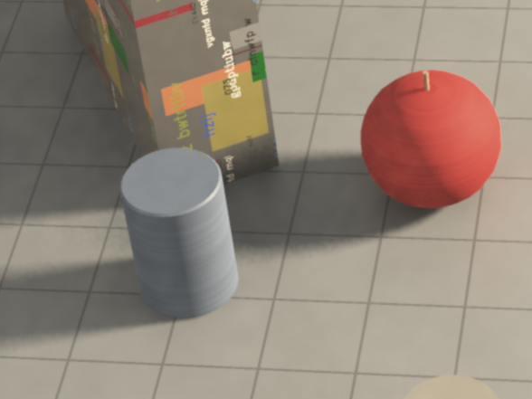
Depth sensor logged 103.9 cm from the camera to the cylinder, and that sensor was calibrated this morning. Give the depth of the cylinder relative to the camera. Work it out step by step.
Distance = 103.9 cm (given)
No estimate is needed, so the answer is 103.9 cm.
